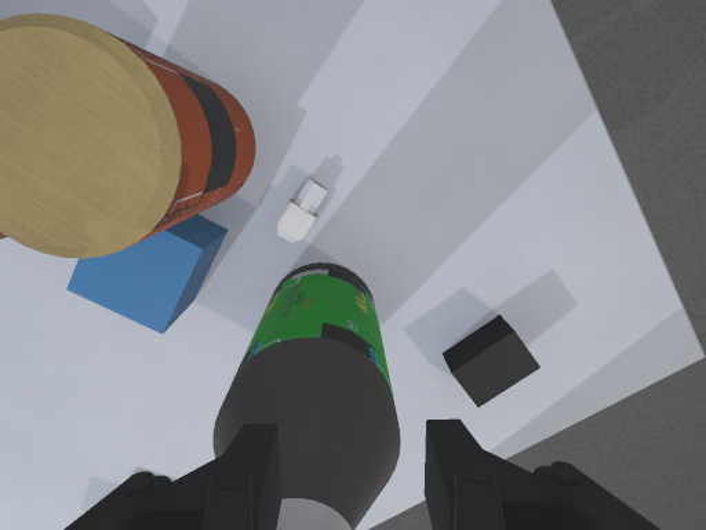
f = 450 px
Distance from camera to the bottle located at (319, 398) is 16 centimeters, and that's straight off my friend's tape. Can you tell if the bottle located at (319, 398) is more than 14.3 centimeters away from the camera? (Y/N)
Y

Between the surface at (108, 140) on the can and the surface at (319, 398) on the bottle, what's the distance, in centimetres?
roughly 11.2 centimeters

